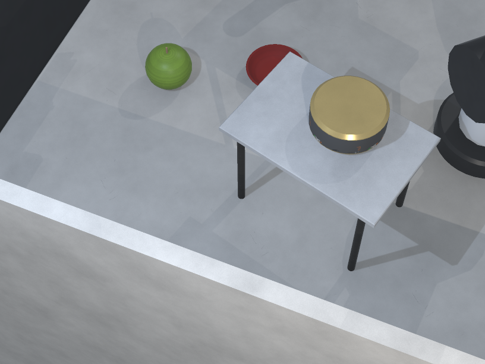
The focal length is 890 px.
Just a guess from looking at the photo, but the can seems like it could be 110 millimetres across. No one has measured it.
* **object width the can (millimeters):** 82
